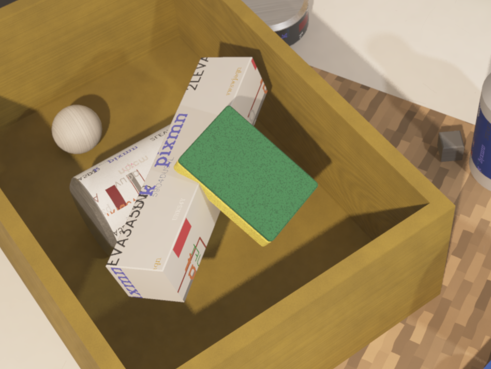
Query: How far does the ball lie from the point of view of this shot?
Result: About 0.846 metres.
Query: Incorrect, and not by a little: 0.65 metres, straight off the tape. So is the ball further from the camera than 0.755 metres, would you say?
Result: Nope.
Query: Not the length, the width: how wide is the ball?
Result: About 0.032 metres.
